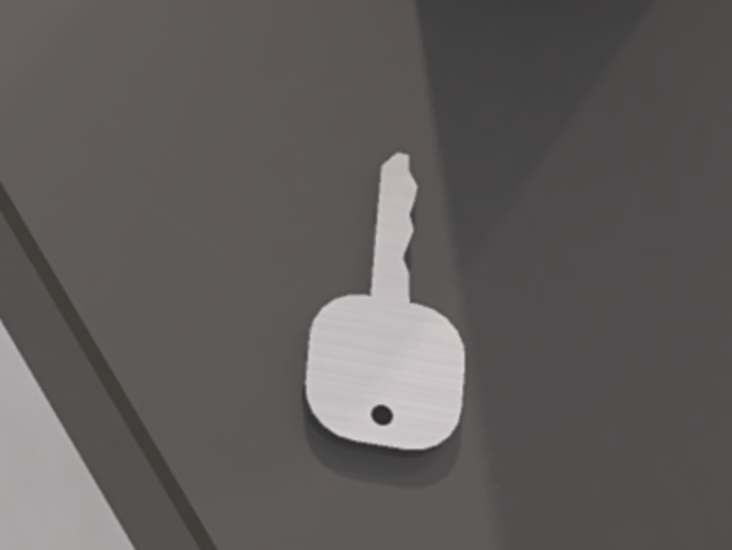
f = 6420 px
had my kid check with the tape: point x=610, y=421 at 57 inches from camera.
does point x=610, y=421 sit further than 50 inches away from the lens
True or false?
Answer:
true
